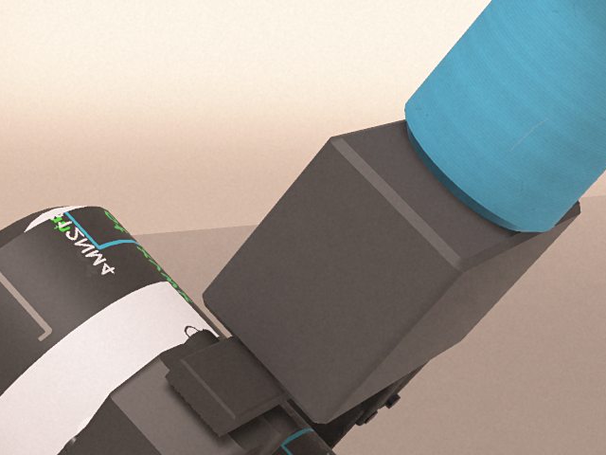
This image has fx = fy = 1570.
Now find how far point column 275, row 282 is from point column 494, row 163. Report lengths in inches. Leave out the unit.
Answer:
2
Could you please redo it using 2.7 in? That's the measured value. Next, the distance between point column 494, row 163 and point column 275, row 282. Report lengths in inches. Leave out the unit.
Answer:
2.7
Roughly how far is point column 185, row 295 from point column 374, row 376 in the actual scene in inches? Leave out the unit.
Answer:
4.7
